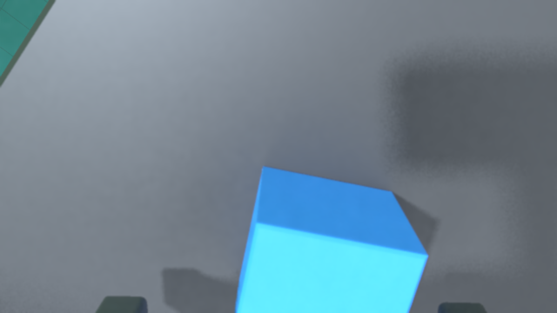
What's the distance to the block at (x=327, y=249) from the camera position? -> 0.087 meters.
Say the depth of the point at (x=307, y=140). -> 0.114 meters.
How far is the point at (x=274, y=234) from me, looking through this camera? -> 0.086 meters.
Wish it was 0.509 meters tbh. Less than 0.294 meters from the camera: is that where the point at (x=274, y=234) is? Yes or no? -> Yes.
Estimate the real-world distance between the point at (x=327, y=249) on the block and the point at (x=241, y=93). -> 0.043 meters.
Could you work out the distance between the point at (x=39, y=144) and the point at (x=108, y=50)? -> 0.029 meters.
